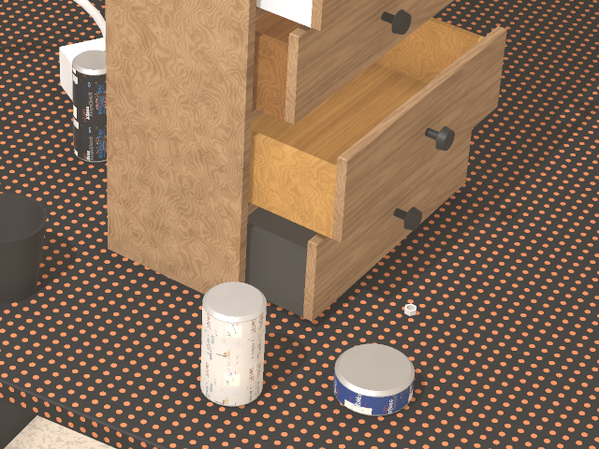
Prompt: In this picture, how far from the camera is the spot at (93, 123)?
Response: ~8.1 ft

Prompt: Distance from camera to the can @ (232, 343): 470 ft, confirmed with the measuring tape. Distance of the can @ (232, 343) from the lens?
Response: It looks closer to 6.9 ft, so I'd double-check that 470 ft.

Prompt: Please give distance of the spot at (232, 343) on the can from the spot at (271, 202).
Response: ~0.6 ft

